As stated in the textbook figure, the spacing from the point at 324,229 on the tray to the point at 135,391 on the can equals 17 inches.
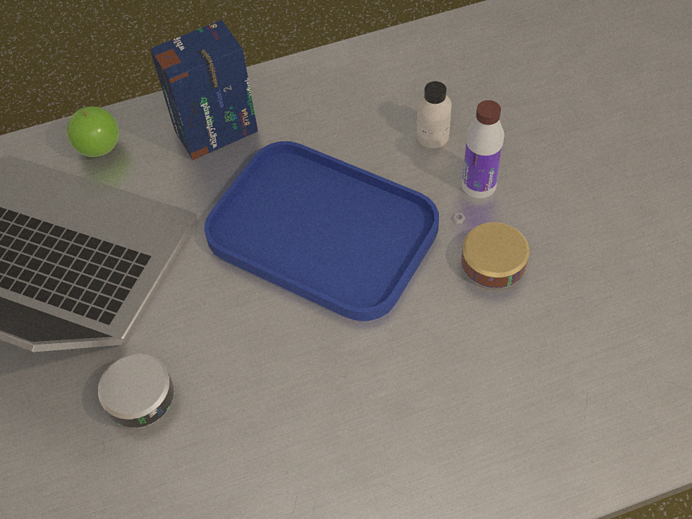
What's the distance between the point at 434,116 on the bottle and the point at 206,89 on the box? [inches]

16

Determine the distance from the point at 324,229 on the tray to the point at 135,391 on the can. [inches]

17

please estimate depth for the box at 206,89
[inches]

61.5

